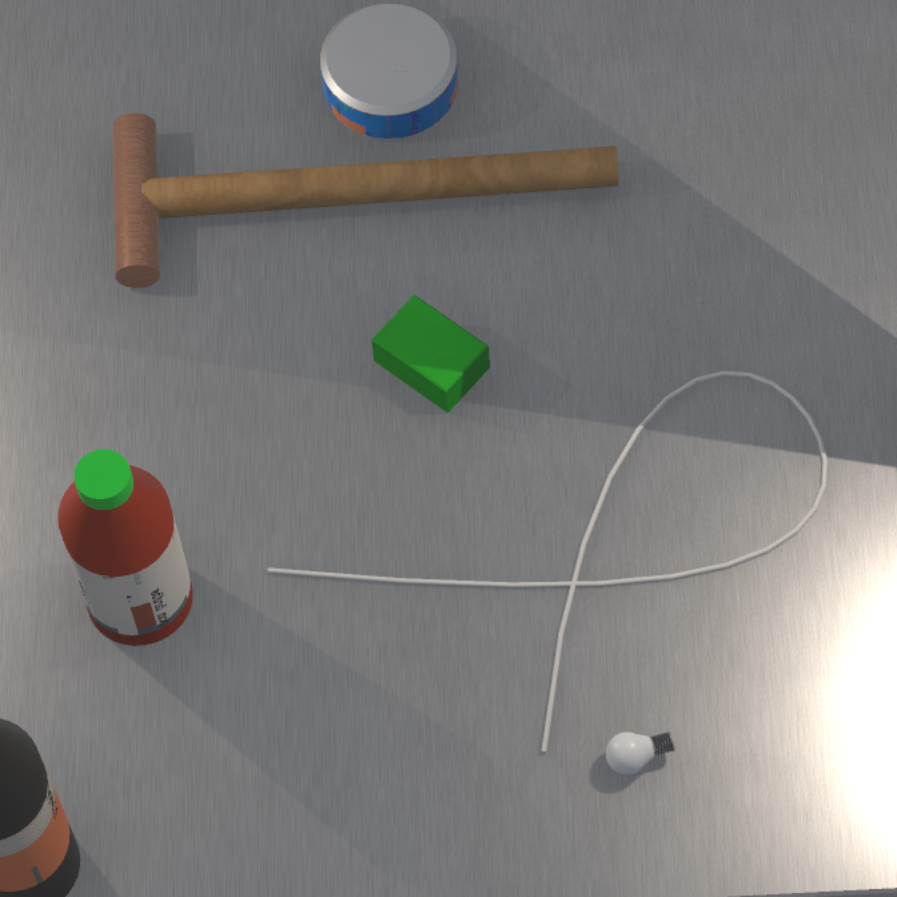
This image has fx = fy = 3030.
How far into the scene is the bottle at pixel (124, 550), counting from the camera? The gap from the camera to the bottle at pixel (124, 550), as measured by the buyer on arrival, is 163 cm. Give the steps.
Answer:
Distance = 163.0 cm (given)
No estimate is needed, so the answer is 163.0 cm.
